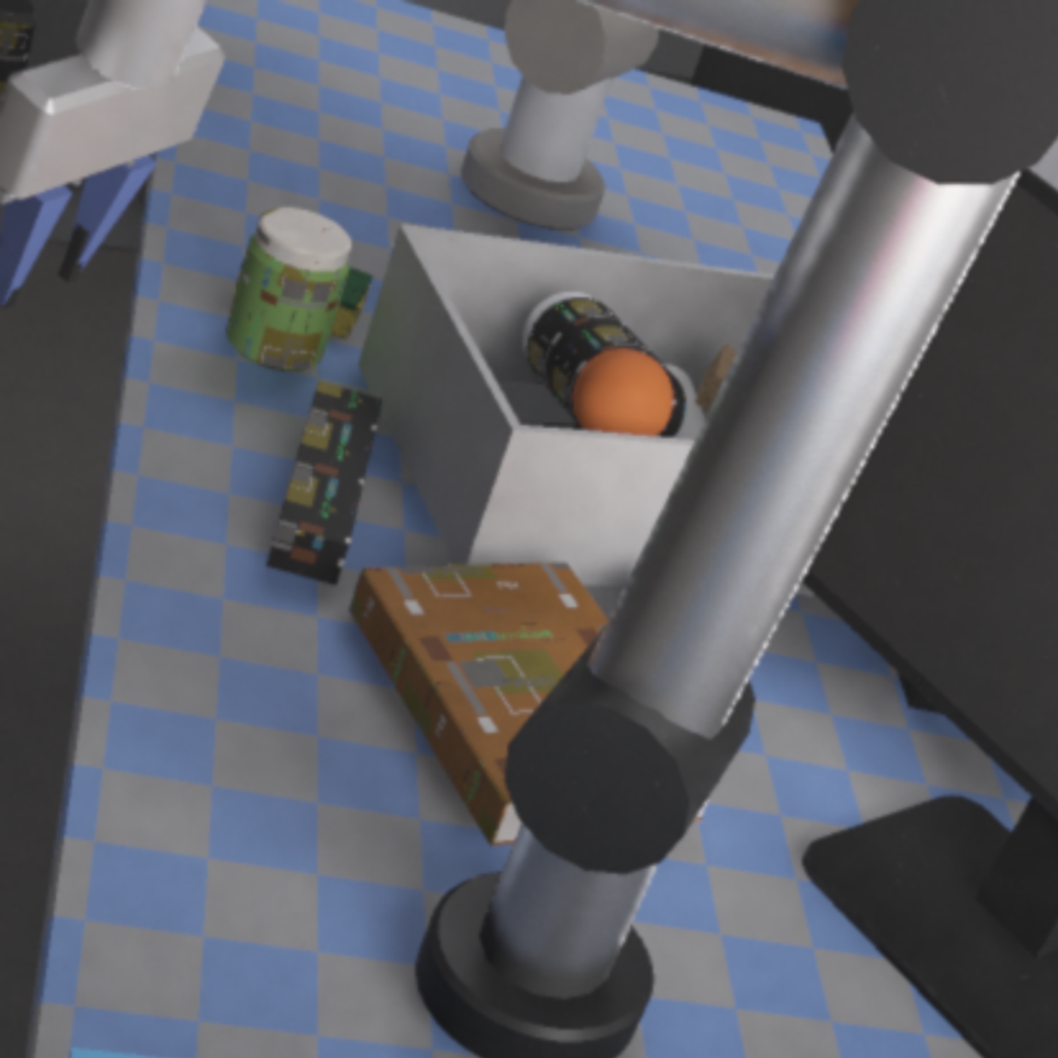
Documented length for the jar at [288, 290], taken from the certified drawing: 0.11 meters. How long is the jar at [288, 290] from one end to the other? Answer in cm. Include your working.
True span ~ 11.0 cm (as stated)
So the length is 11.0 cm.
